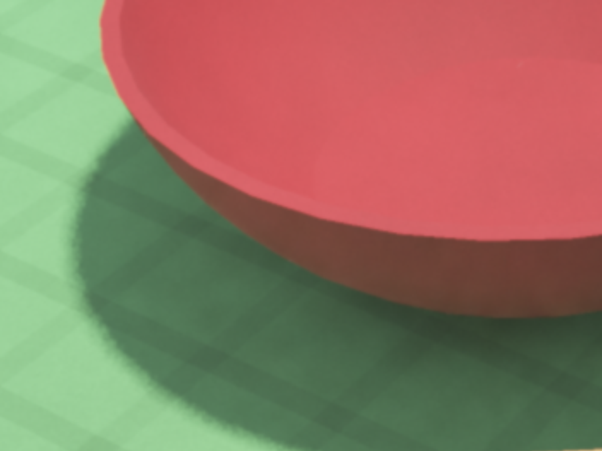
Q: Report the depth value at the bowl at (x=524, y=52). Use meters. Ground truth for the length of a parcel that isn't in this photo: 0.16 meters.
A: Roughly 0.38 meters.
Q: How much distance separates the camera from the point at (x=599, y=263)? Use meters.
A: I'd estimate 0.29 meters.
